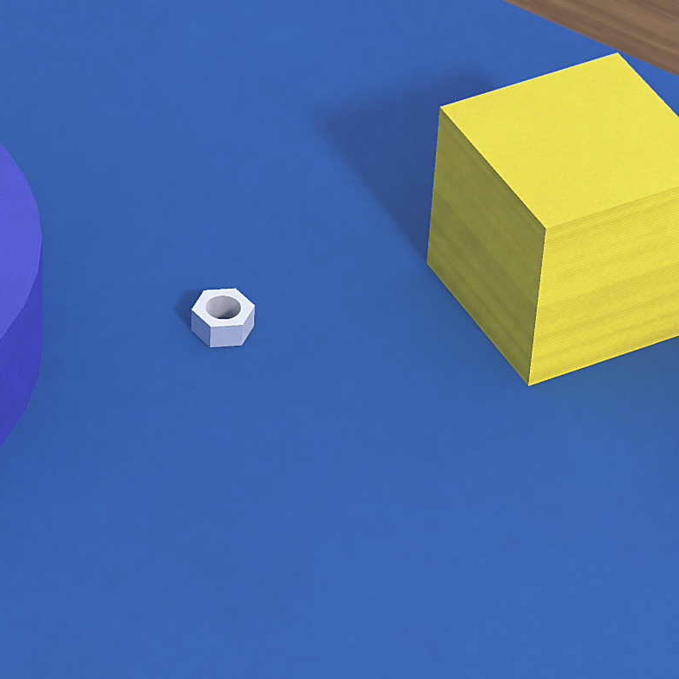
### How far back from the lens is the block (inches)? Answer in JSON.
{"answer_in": 24.6}

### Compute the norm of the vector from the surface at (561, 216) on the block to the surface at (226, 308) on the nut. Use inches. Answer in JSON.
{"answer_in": 2.6}

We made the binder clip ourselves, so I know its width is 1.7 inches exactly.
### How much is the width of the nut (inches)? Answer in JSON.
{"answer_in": 0.4}

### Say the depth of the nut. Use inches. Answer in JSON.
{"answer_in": 25.9}

